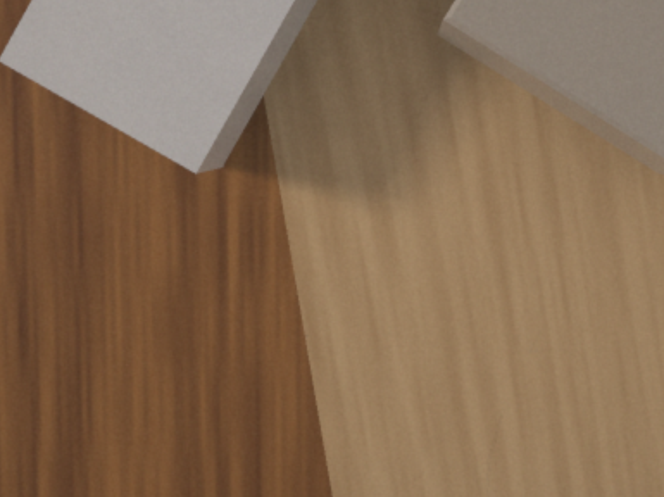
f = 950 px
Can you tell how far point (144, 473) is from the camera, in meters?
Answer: 0.23 meters
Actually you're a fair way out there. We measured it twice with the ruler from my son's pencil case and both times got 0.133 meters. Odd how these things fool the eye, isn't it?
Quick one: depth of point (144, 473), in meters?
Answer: 0.133 meters
